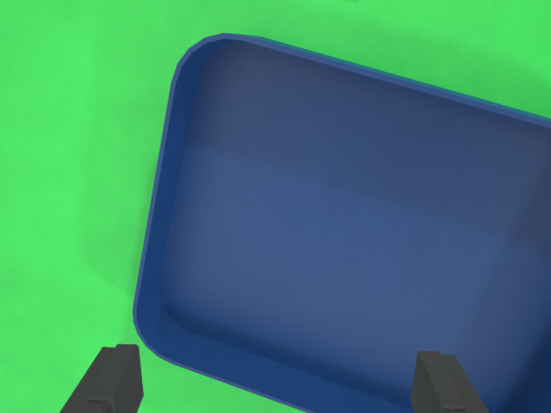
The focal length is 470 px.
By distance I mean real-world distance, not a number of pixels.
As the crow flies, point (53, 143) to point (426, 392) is 23 cm.
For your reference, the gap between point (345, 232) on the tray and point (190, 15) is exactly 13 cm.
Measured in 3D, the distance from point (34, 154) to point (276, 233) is 14 cm.
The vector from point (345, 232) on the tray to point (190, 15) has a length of 13 cm.
